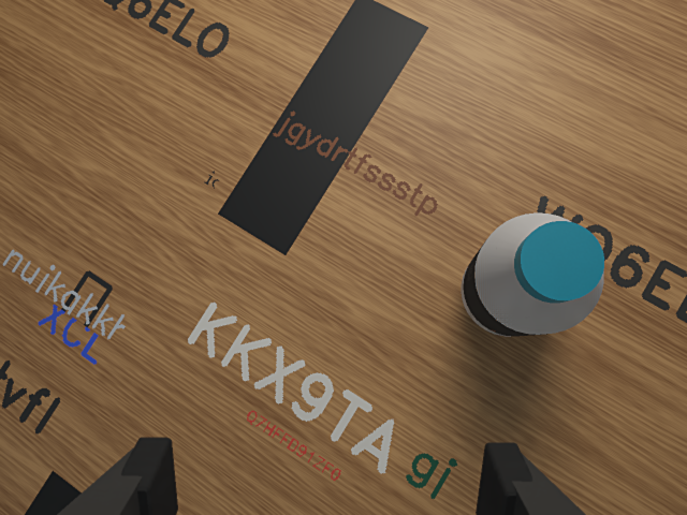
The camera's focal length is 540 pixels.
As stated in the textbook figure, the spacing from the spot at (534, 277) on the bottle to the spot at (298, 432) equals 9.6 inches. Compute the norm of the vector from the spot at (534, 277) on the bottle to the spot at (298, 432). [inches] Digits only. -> 9.6
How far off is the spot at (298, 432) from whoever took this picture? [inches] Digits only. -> 17.1
